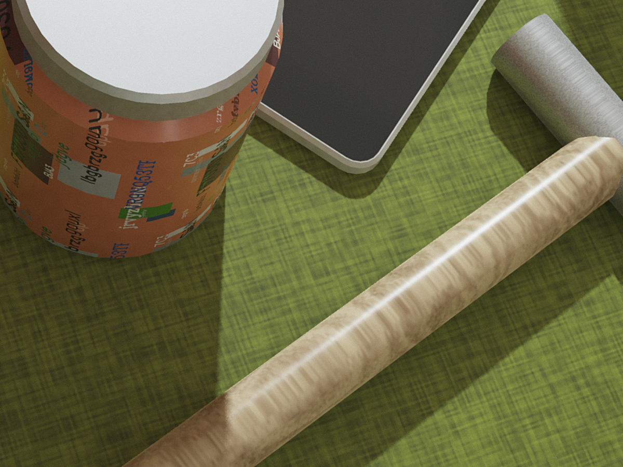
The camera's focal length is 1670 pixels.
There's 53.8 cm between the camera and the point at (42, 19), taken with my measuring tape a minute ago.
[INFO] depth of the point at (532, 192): 67.9 cm.
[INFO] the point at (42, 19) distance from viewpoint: 53.8 cm.
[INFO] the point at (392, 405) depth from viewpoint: 66.2 cm.
